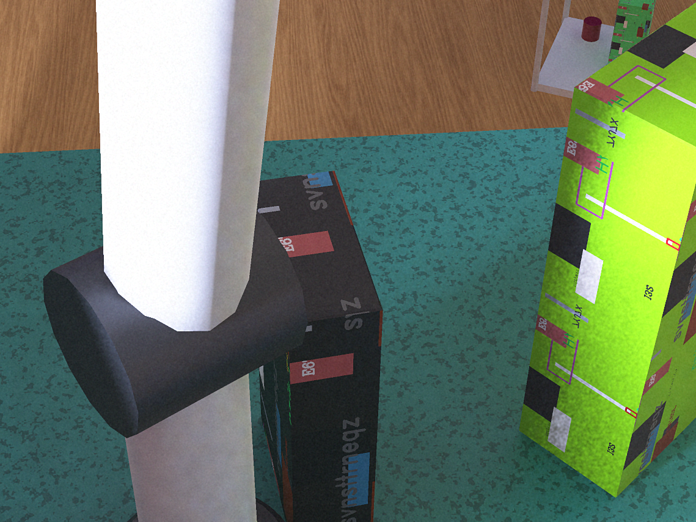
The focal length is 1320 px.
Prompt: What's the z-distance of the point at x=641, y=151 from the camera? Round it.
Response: 53 centimeters

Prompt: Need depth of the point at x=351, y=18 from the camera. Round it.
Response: 266 centimeters

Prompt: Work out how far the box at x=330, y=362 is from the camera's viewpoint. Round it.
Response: 54 centimeters

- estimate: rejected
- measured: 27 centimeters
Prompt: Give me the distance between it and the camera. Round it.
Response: 27 centimeters

